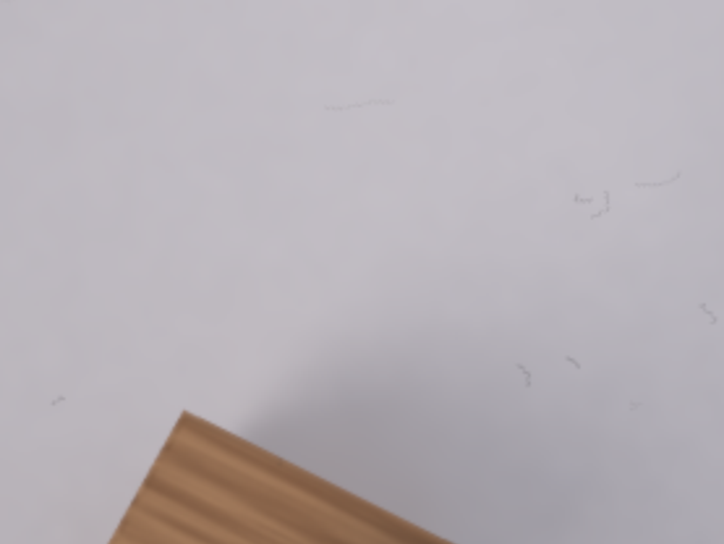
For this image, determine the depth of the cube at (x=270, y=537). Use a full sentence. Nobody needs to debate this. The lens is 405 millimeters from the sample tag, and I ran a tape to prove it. In camera coordinates, the cube at (x=270, y=537) has a depth of 110 millimeters.
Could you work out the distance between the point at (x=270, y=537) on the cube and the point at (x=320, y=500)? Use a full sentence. Going straight from the point at (x=270, y=537) on the cube to the point at (x=320, y=500) covers 6 millimeters.
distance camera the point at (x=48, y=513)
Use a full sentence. The range from the camera to the point at (x=48, y=513) is 141 millimeters.
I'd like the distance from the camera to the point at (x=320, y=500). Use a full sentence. In camera coordinates, the point at (x=320, y=500) has a depth of 111 millimeters.
